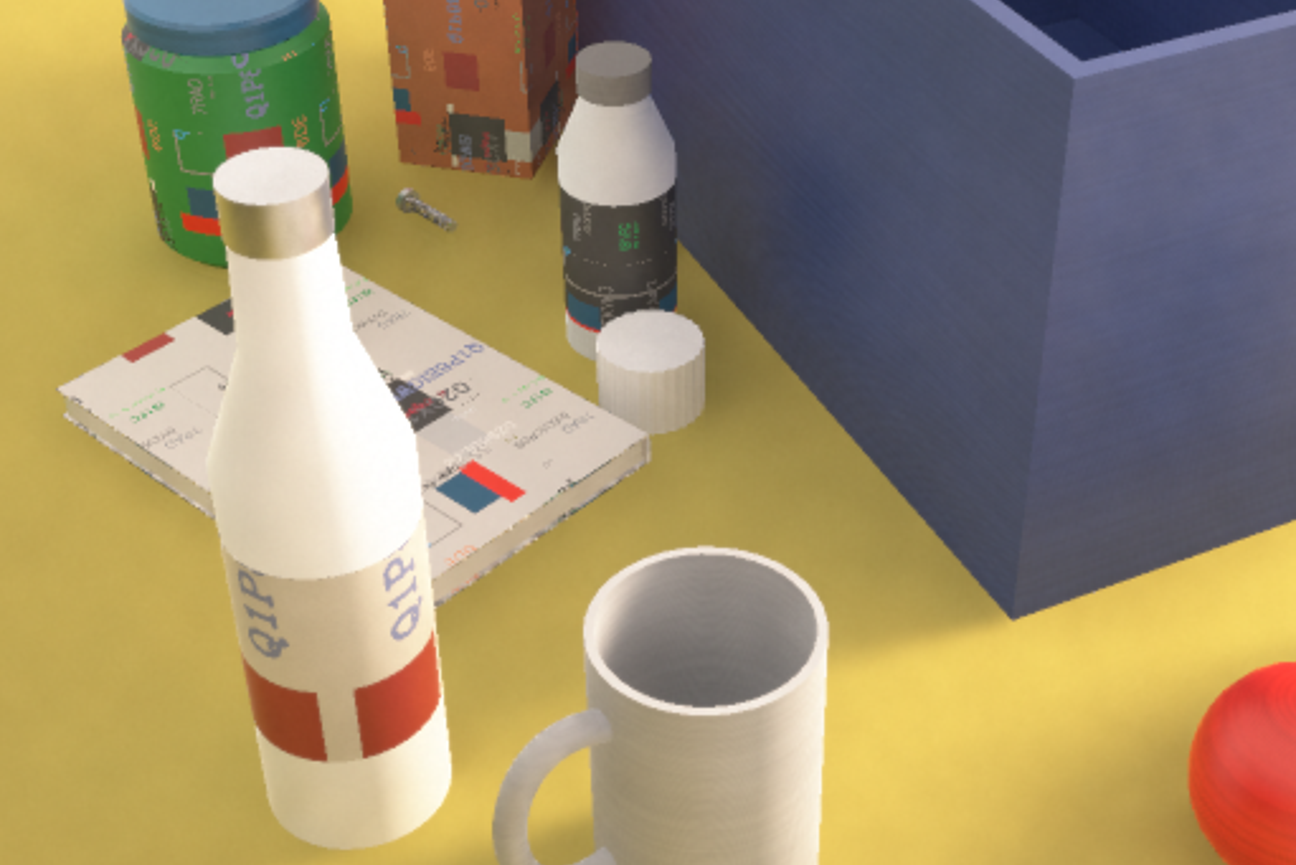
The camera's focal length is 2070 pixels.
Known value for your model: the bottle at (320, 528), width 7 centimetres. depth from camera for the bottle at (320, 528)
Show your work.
True span = 7.0 cm, as given
Opposite edges: (215, 512), (419, 483)
Span in the image = √((419 − 215)² + (512 − 483)²) = 206 px
Distance = focal length × true span ÷ span in the image = 2070 × 7.0 ÷ 206 = 70.3 cm
